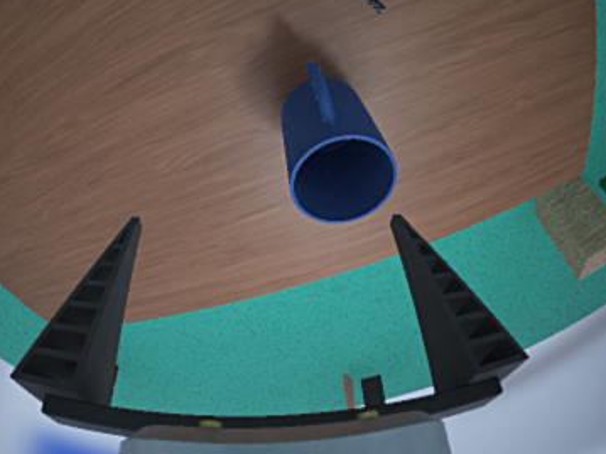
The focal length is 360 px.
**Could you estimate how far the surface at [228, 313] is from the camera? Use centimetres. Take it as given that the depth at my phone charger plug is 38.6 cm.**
223.8 cm.

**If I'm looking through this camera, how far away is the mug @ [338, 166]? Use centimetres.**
36 cm.

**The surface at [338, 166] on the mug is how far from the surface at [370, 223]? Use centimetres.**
14 cm.

